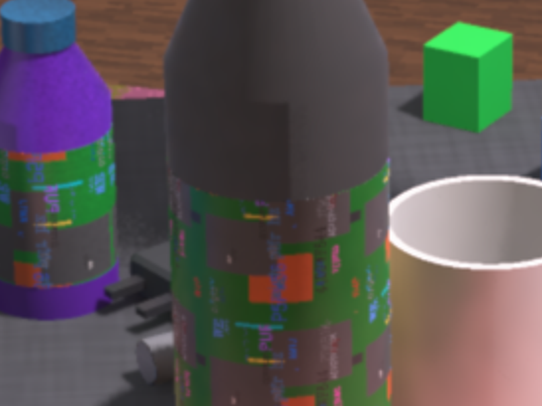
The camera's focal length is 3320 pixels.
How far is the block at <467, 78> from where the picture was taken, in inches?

Approx. 59 inches.

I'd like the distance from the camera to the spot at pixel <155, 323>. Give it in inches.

Approx. 52.9 inches.

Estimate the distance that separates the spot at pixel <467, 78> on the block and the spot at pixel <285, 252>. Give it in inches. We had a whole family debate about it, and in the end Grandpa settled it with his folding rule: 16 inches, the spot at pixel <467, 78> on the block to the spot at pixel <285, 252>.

16 inches.

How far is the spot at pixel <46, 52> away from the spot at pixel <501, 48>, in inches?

Approx. 10.9 inches.

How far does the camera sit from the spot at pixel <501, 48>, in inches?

Approx. 59.6 inches.

